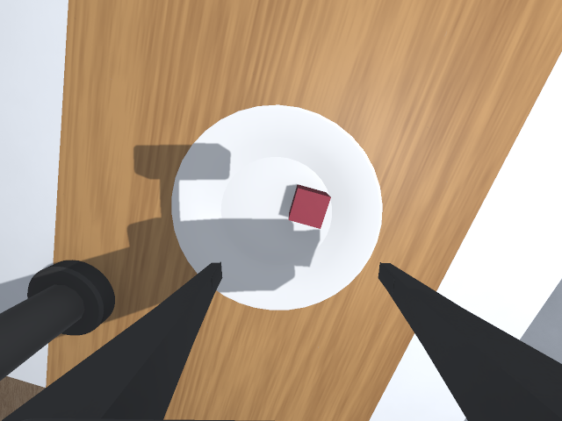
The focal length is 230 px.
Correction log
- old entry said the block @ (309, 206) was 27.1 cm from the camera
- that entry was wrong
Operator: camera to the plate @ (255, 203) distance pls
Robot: about 23.5 cm
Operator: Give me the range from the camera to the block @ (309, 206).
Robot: about 20.2 cm
